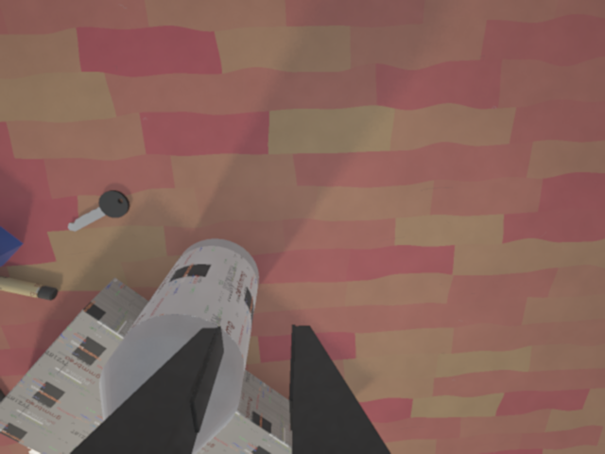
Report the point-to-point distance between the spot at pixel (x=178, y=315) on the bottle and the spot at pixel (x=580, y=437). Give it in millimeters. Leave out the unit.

447

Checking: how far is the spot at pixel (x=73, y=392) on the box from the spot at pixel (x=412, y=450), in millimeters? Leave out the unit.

327

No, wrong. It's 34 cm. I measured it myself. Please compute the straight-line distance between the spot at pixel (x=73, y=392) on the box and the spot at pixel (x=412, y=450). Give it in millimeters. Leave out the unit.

340

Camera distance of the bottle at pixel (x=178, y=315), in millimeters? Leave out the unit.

179

